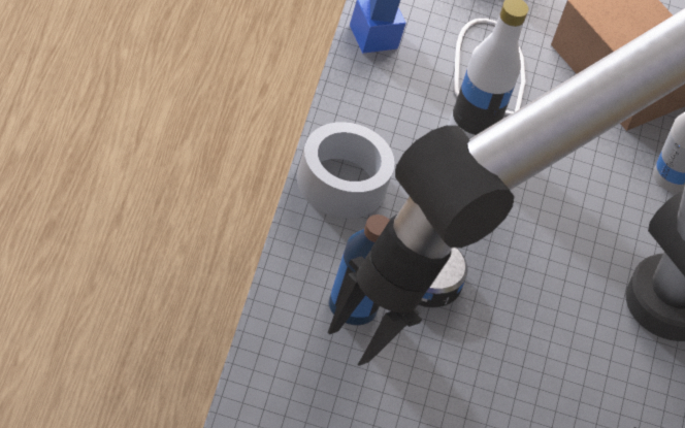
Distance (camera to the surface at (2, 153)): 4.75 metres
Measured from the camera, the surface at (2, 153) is 4.75 metres away.
